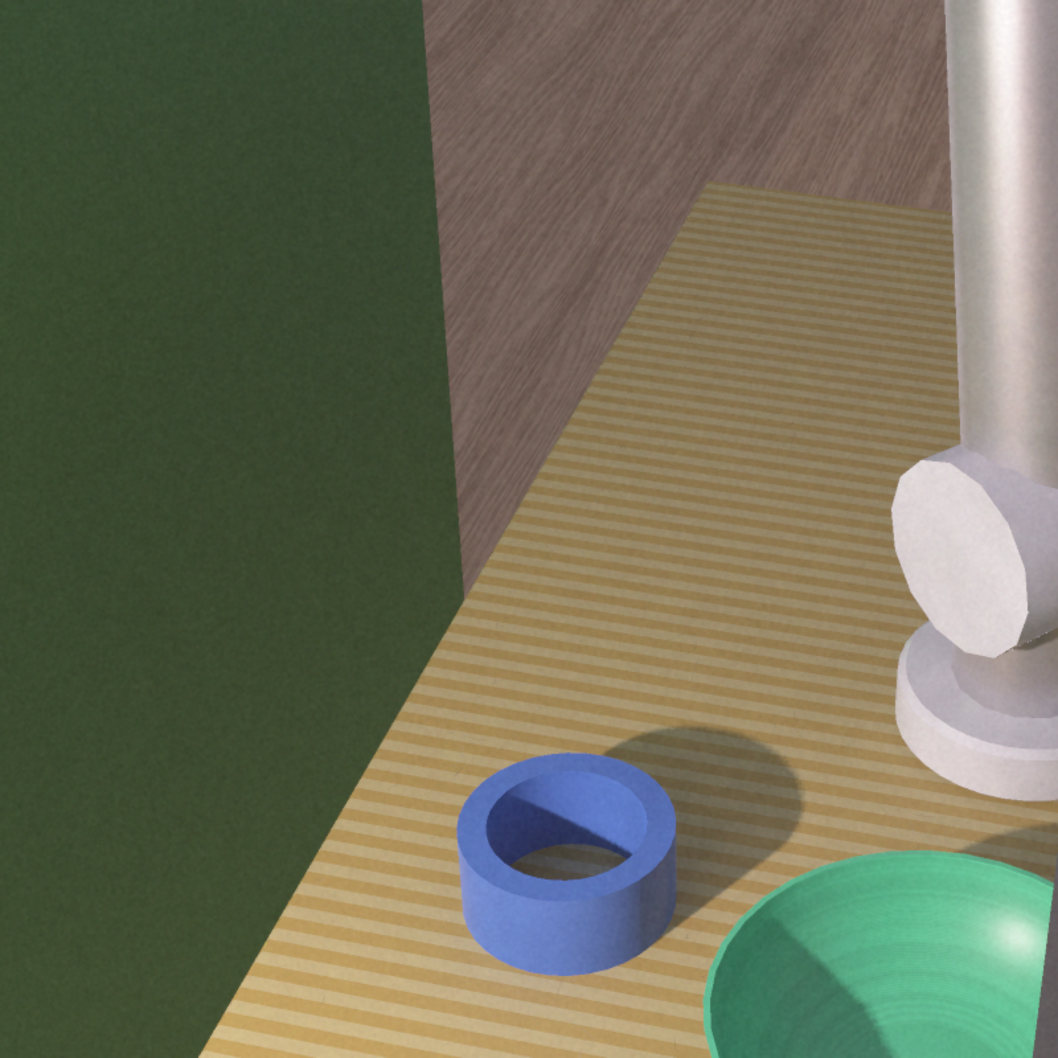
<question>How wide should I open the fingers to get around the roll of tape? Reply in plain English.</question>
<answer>My estimate is 100 mm.</answer>
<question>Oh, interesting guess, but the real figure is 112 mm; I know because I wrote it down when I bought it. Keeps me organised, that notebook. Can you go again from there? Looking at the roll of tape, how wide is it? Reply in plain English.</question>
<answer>112 mm</answer>
